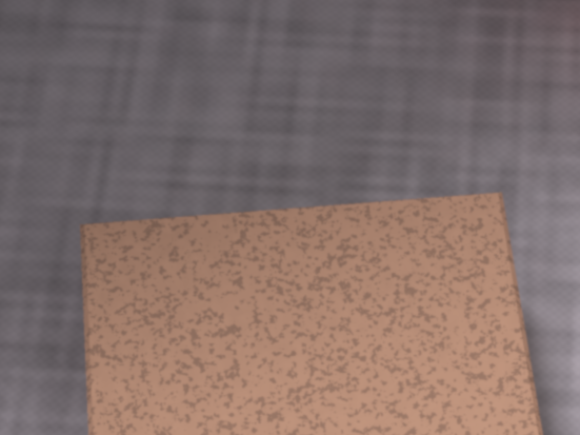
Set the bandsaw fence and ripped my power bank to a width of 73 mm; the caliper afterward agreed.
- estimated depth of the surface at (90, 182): 471 mm.
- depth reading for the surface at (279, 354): 415 mm.
